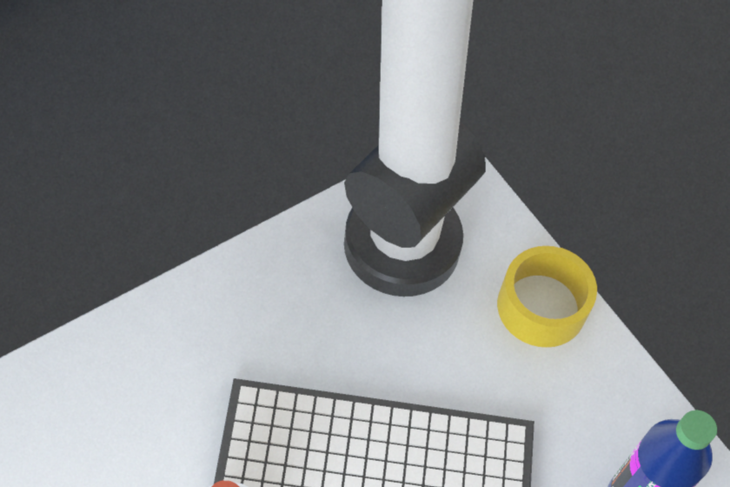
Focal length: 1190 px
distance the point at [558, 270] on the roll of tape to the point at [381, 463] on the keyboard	28.8 centimeters
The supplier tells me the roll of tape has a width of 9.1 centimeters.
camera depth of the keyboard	114.4 centimeters
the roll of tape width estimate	9.1 centimeters
